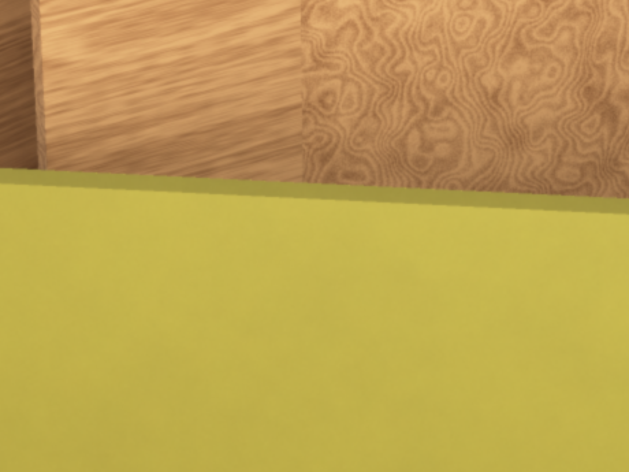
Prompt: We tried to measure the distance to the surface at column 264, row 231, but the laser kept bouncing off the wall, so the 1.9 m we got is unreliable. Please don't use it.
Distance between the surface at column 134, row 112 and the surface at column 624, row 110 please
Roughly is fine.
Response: 0.4 m

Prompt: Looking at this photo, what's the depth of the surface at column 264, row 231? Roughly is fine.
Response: 2.5 m

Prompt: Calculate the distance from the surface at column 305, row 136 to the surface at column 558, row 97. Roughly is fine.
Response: 0.2 m

